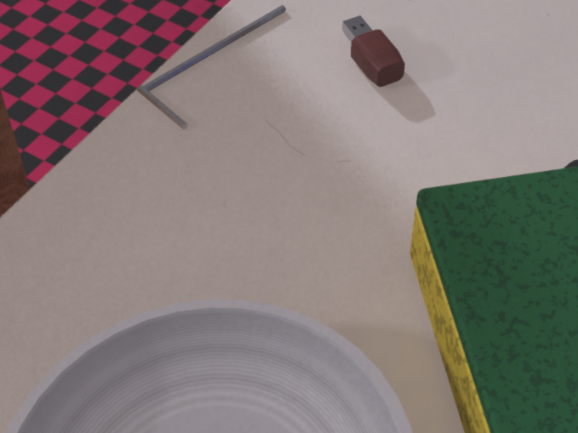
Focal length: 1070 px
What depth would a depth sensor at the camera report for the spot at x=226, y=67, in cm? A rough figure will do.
About 41 cm.
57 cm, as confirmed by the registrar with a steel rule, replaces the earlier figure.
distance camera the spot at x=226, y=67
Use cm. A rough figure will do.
It's 57 cm away.
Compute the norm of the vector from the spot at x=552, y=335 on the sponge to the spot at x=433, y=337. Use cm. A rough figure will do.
It comes to 7 cm.
